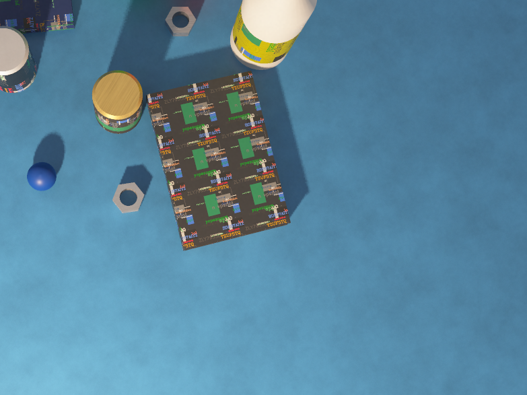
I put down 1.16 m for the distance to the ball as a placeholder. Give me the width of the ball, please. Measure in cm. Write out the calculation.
Distance from the camera ~ 141.2 cm
Opposite edges: (31, 186), (51, 166)
Apparent span = sqrt((51 - 31)**2 + (186 - 166)**2) = 28 px
Focal length ~ 1040 px
Actual span = distance from the camera * apparent span / focal length = 141.2 * 28 / 1040 = 3.8 cm
